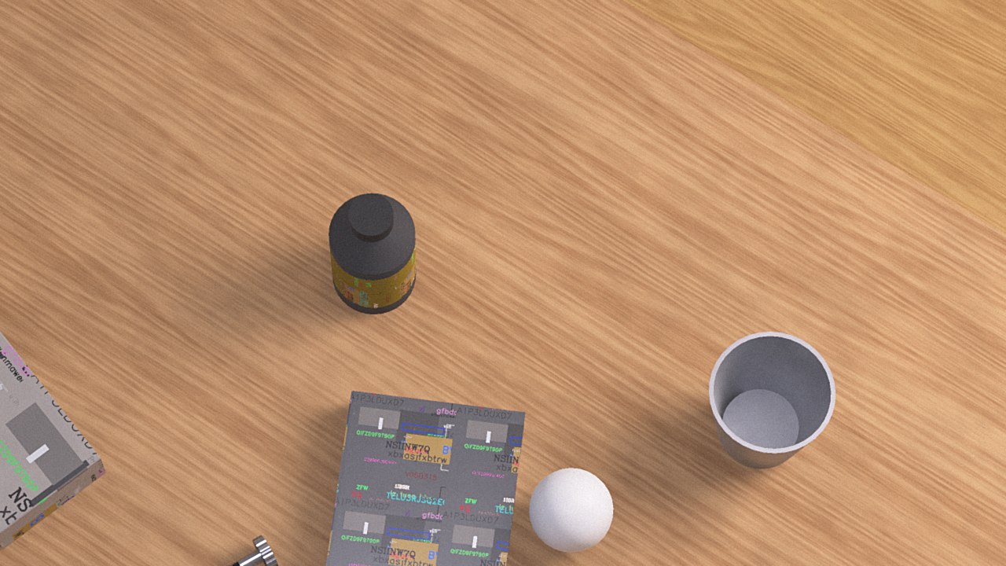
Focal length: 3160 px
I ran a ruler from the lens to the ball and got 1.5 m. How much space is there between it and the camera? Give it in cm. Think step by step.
Depth = 150.0 cm (your figure)
Answer: 150.0 cm
